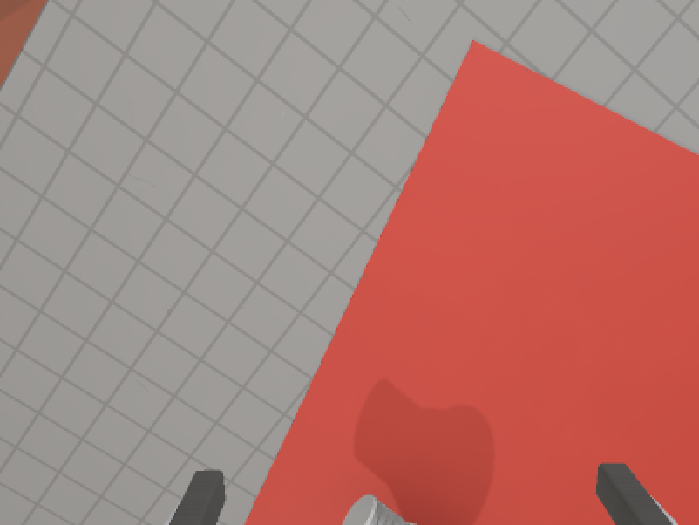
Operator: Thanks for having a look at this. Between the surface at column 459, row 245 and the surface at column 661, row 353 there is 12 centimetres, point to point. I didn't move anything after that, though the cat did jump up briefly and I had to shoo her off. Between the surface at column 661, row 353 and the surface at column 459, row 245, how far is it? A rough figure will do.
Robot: 12 centimetres.
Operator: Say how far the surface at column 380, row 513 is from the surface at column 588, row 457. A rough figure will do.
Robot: Roughly 12 centimetres.
